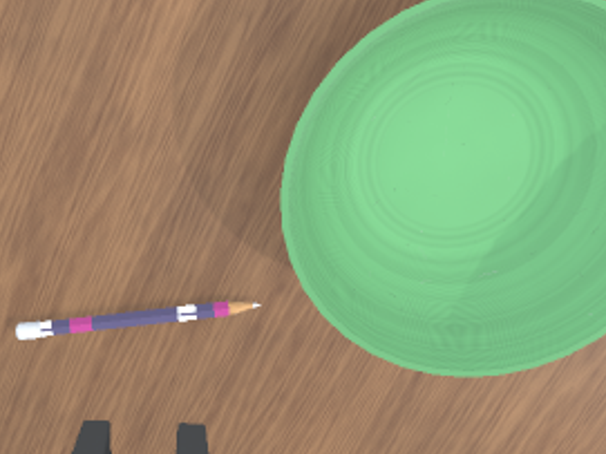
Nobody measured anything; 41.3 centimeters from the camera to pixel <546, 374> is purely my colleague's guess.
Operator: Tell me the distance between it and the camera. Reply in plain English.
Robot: Pixel <546, 374> has a depth from the camera of 40.9 centimeters.
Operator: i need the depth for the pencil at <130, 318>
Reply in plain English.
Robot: The camera is separated from the pencil at <130, 318> by 36 centimeters.
